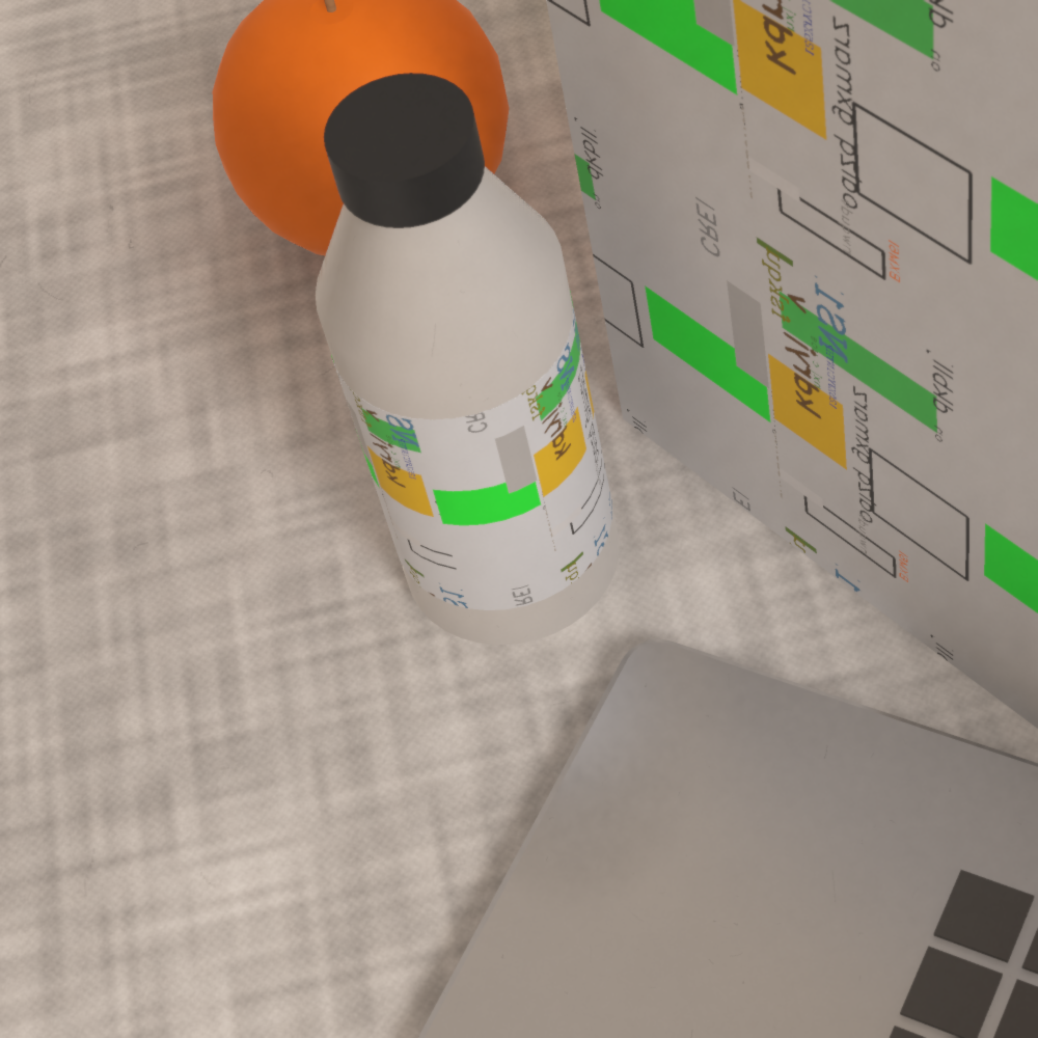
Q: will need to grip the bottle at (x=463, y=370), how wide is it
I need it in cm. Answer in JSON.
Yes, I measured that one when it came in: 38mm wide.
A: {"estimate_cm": 3.8}
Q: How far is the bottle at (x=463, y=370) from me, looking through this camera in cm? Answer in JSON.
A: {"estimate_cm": 34.6}
